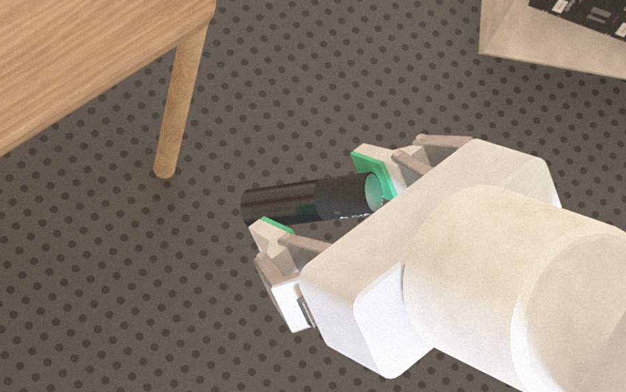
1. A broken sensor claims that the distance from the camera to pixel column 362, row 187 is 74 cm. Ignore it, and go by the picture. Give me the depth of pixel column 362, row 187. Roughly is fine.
71 cm.
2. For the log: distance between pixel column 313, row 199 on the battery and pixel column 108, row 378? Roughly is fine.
119 cm.
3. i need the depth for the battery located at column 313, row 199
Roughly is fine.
73 cm.
